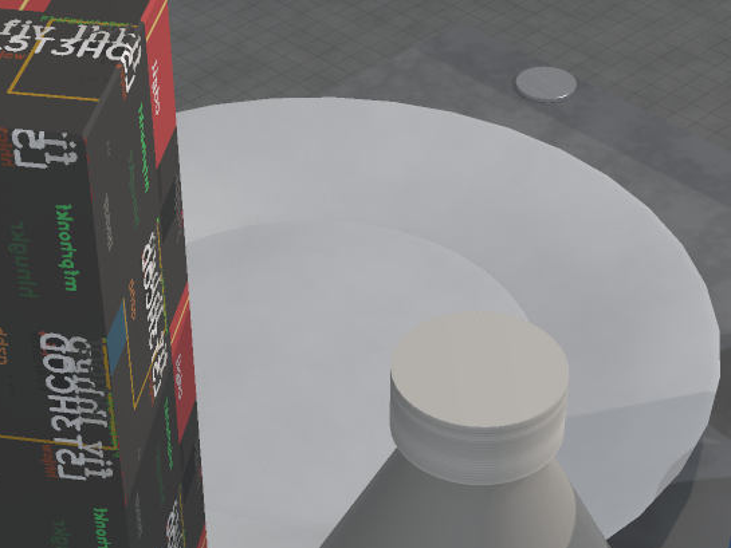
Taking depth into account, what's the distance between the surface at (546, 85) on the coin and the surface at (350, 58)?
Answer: About 1636 mm
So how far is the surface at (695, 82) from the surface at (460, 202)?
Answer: About 1712 mm
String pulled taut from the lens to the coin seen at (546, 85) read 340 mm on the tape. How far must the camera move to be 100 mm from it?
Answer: 240 mm
